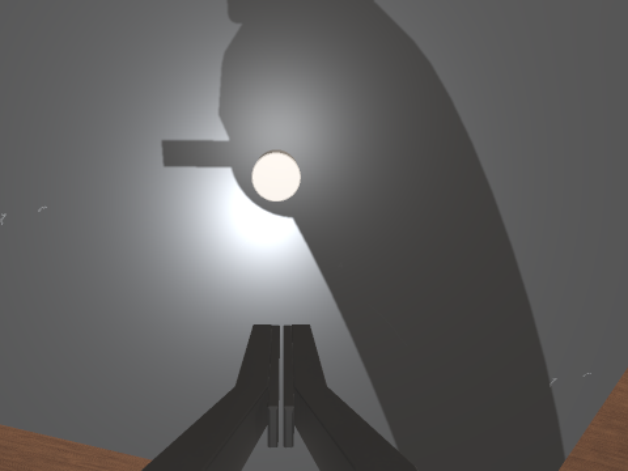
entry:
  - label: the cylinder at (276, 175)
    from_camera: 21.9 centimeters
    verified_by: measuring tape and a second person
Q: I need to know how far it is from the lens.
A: 21.9 centimeters
